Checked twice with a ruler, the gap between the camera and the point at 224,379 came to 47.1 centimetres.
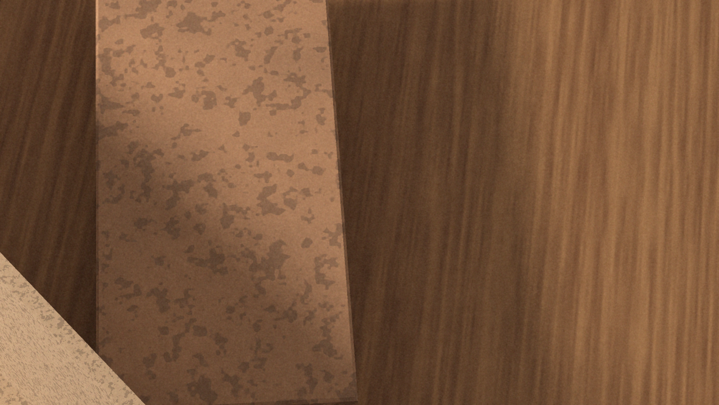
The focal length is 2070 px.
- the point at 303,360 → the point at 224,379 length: 1.8 centimetres
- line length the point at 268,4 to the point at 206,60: 2.3 centimetres
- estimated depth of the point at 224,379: 47.1 centimetres
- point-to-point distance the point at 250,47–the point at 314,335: 8.3 centimetres
